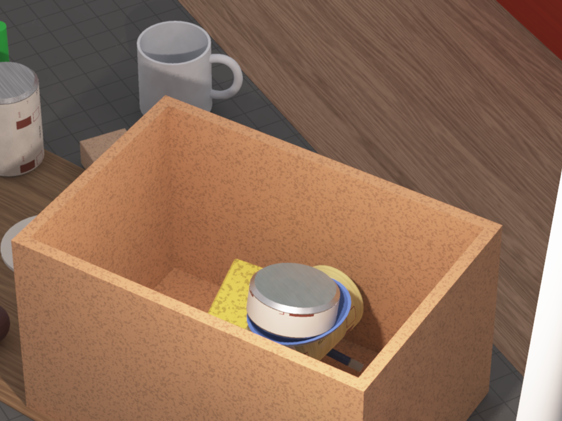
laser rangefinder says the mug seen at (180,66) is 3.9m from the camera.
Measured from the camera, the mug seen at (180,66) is 3.9m away.
